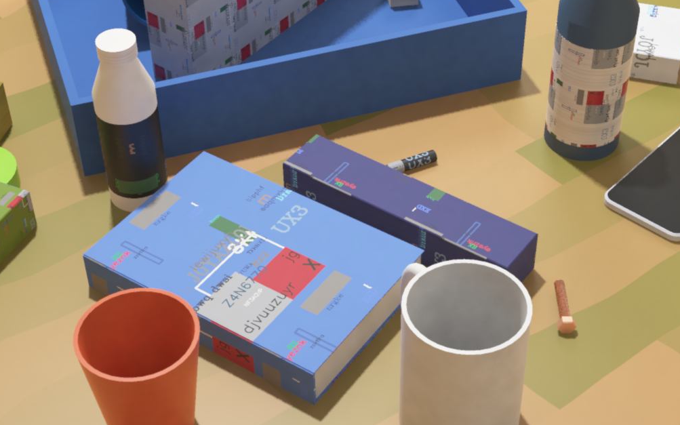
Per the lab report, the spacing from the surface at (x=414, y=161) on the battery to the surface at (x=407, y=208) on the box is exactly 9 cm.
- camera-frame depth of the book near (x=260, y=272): 92.2 cm
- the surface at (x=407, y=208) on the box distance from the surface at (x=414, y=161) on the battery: 9 cm
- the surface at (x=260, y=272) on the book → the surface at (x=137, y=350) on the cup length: 11.1 cm
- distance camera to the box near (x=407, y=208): 96.2 cm
